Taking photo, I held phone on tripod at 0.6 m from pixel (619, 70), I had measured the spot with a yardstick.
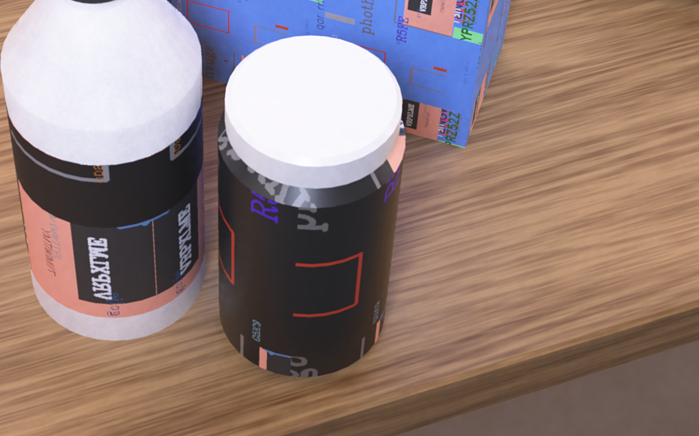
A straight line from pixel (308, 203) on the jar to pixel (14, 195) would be 0.14 m long.
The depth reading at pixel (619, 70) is 0.6 m.
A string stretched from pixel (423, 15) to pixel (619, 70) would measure 0.1 m.
